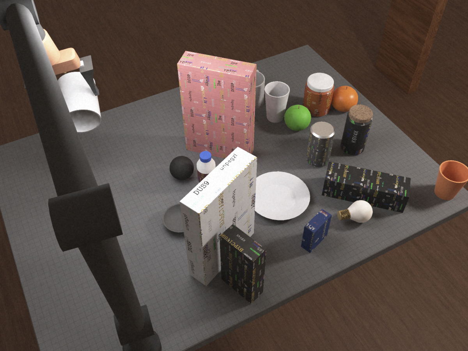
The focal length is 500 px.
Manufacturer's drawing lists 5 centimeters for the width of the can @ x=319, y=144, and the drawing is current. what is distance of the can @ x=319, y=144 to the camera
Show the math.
Real size = 5.0 cm (as stated)
Opposite edges: (308, 142), (331, 146)
Size in the image = sqrt((331 - 308)^2 + (146 - 142)^2) = 23 px
Distance from the camera = focal length * real size / size in the image = 500 * 5.0 / 23 = 108.7 cm
